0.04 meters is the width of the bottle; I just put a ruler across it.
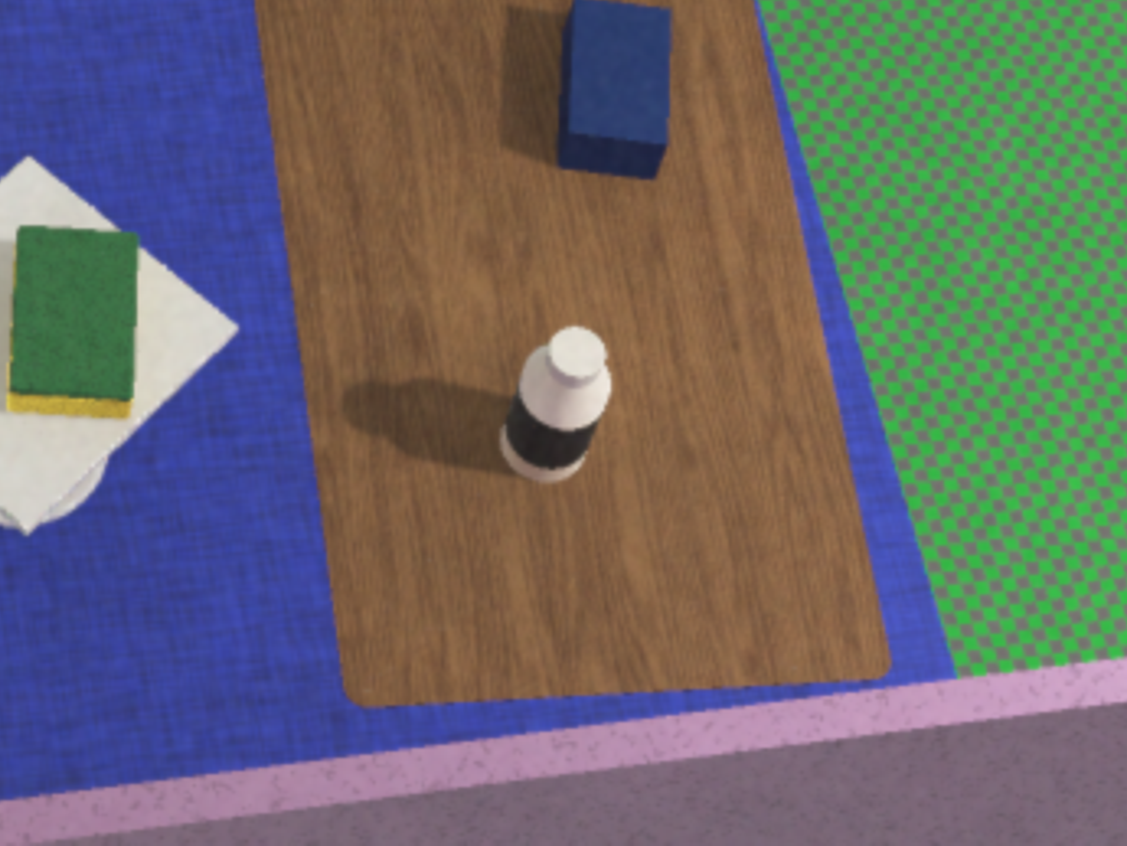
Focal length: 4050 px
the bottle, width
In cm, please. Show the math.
Real size = 4.0 cm, as given
There's nothing to calculate: the width is 4.0 cm.
